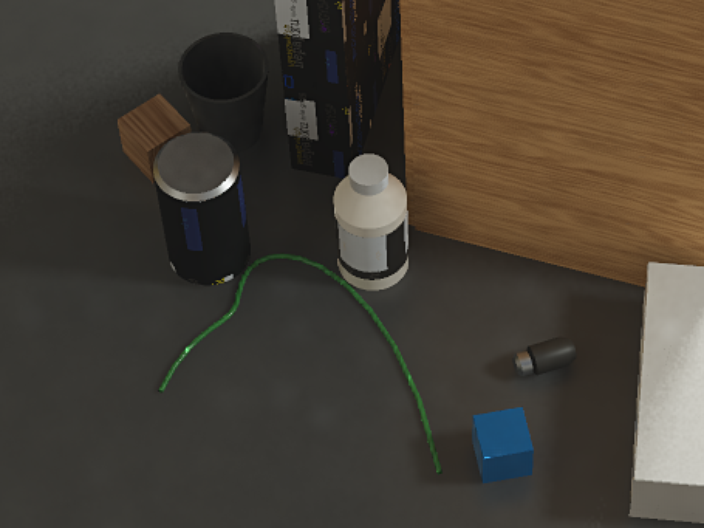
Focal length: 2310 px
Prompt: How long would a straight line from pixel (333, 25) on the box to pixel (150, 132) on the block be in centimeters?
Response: About 22 cm

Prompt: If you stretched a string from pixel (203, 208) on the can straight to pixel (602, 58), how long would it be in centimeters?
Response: About 33 cm

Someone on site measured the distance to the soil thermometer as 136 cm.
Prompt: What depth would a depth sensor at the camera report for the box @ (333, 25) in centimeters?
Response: About 174 cm

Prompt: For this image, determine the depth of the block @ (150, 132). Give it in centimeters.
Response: About 188 cm

